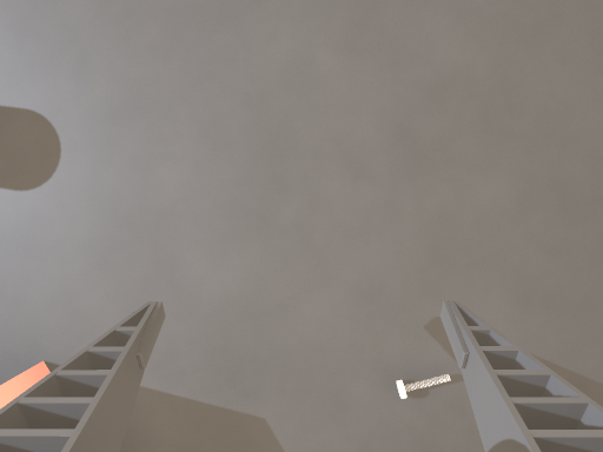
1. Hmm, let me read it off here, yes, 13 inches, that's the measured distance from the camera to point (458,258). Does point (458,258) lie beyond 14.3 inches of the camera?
No
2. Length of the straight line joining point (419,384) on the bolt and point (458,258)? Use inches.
3.8 inches
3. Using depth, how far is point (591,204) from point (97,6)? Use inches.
15.4 inches
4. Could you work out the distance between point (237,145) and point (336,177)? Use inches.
3 inches
